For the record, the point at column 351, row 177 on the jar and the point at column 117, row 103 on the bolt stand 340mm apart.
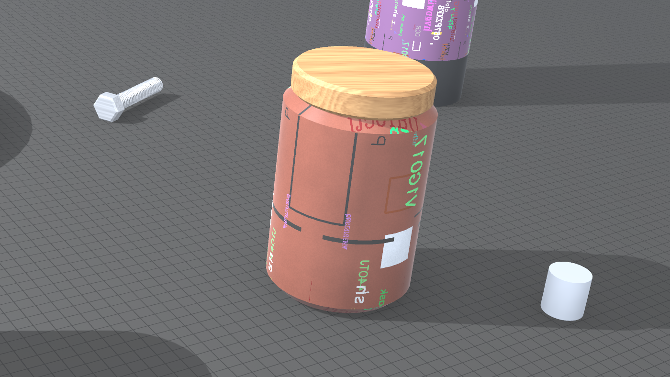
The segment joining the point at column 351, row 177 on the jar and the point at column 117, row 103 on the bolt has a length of 340mm.
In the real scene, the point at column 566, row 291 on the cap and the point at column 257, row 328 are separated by 197mm, point to point.
